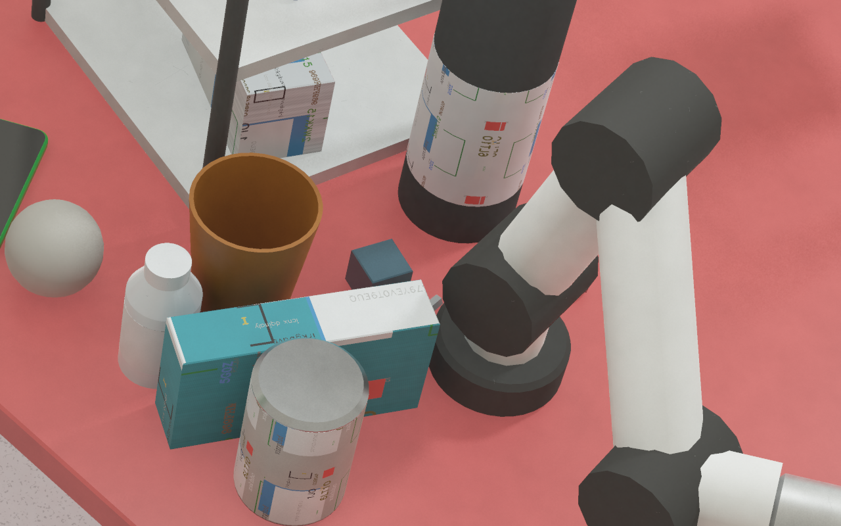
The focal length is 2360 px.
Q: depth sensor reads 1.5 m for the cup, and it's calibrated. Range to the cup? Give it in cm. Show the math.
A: Depth = 150.0 cm (your figure)
So the depth is 150.0 cm.
